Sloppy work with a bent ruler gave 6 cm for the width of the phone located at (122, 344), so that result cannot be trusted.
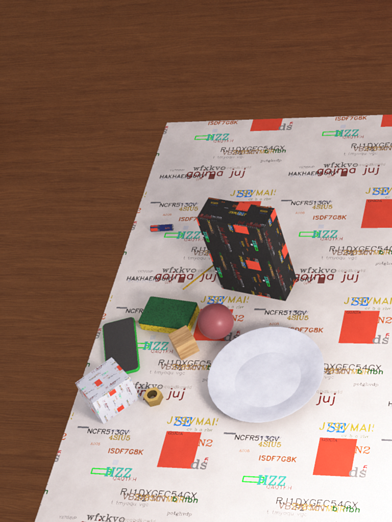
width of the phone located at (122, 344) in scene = 7 cm
